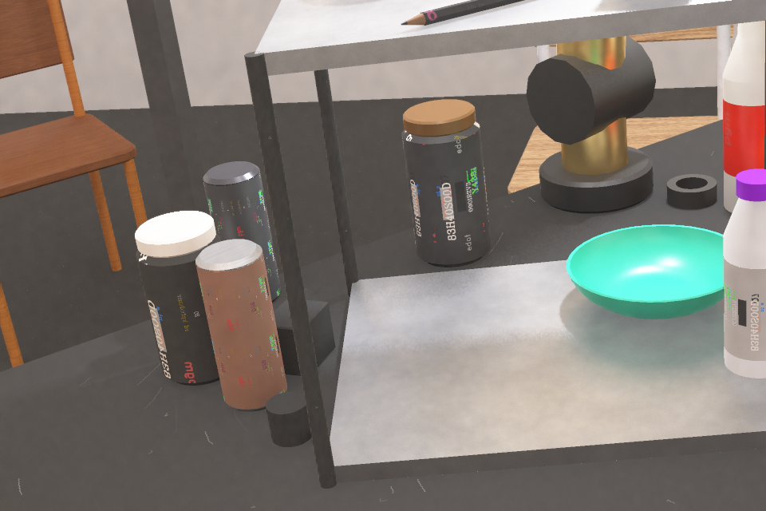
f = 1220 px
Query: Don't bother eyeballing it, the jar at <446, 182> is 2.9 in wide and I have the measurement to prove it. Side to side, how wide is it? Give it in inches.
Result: 2.9 in
